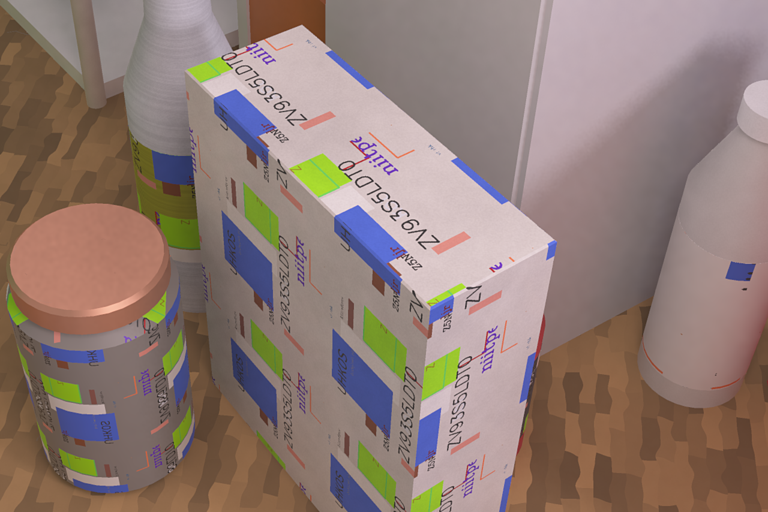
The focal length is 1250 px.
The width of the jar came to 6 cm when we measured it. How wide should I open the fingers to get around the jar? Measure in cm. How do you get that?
Physical span = 6.0 cm (from the question)
There's nothing to calculate: the width is 6.0 cm.
